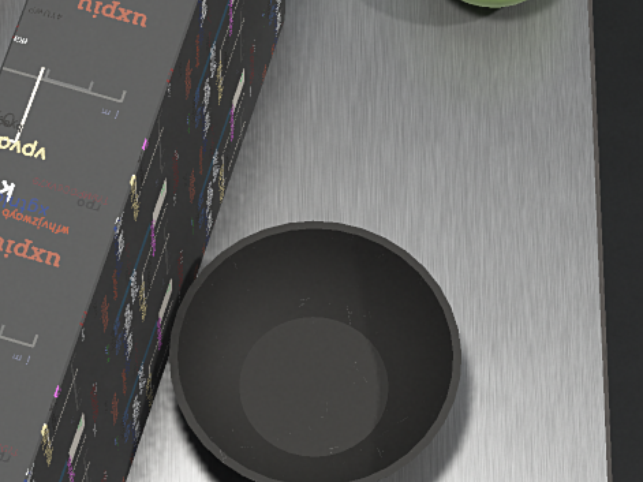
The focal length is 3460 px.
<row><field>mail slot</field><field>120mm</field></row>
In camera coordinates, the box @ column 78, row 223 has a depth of 1065mm.
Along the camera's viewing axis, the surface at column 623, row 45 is 2142mm out.
